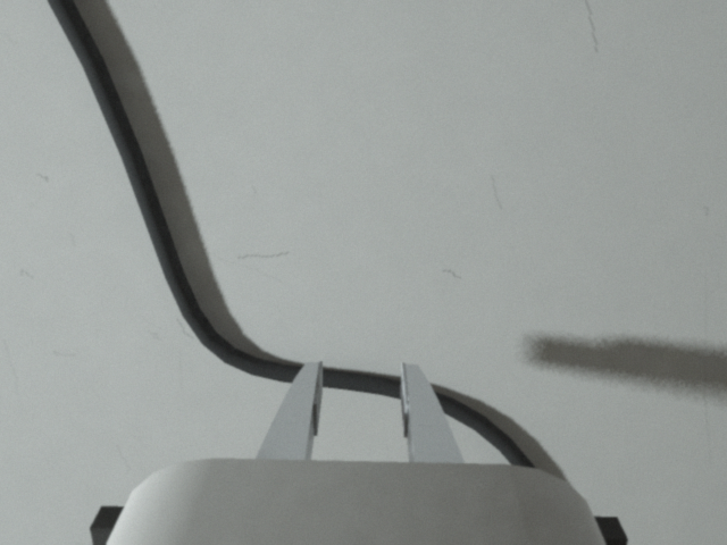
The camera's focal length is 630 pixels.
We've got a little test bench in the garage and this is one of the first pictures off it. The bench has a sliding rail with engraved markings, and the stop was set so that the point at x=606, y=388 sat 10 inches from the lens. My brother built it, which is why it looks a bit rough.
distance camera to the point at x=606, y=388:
10 inches
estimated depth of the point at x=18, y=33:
8.2 inches
